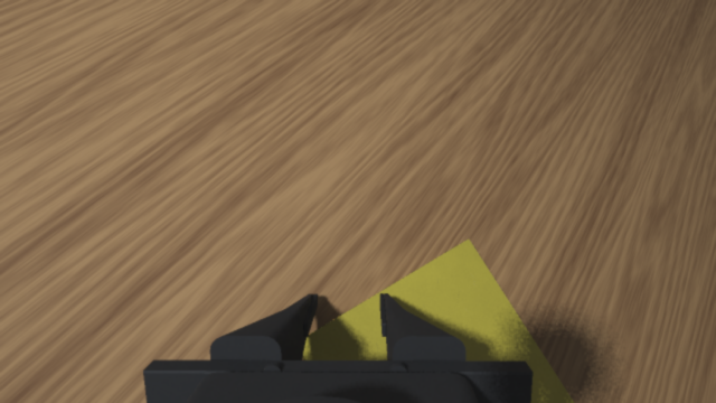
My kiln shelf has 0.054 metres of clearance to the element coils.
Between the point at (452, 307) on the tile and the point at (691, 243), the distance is 0.199 metres.
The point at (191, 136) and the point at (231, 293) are 0.083 metres apart.
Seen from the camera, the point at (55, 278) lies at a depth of 0.152 metres.
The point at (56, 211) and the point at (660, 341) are 0.323 metres apart.
